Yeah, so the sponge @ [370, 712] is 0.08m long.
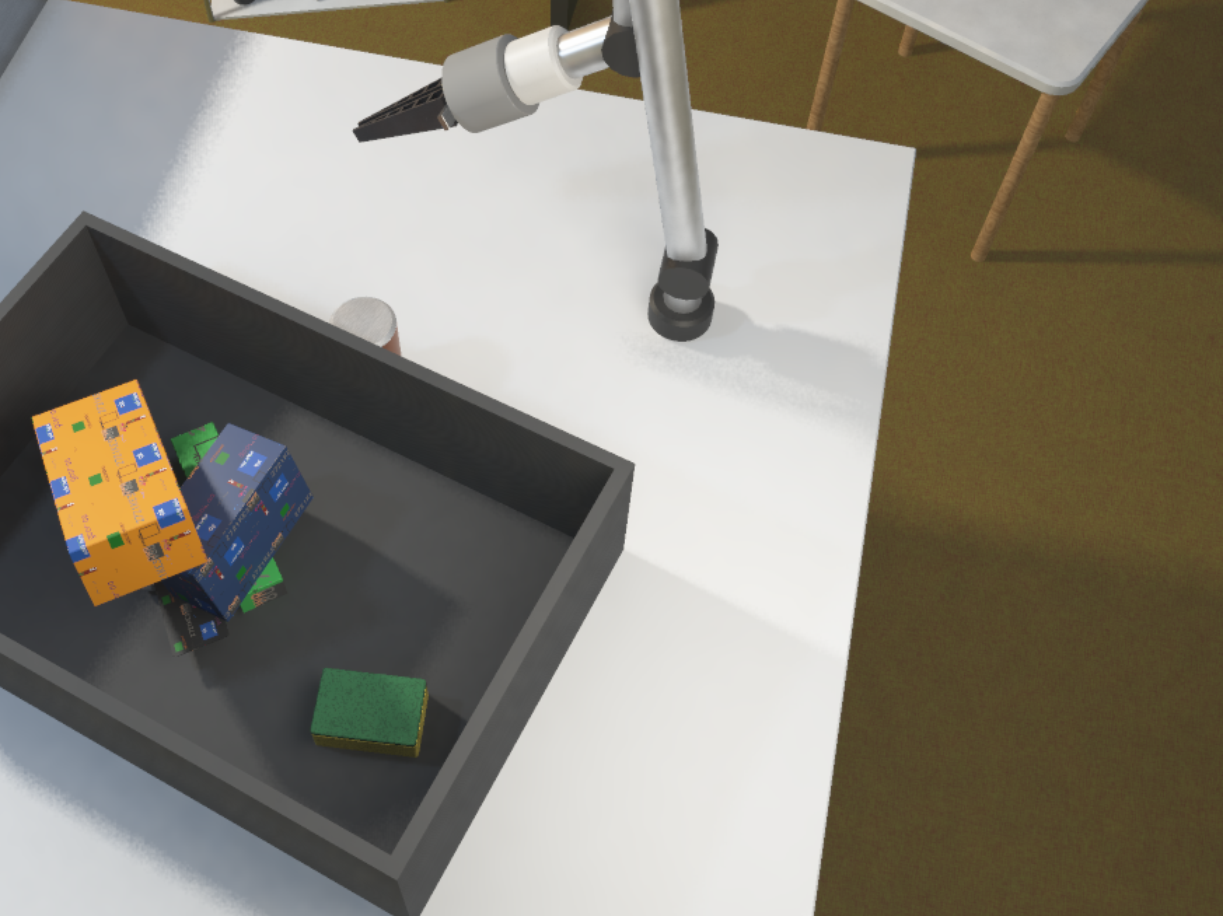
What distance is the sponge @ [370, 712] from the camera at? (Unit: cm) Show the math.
True size ≈ 8.0 cm, as given
Edge pixels: (316, 705), (423, 718)
Size in pixels = √((423 - 316)² + (718 - 705)²) = 108 px
Focal length ≈ 1380 px
Depth = focal length × true size / size in pixels = 1380 × 8.0 / 108 = 102.2 cm
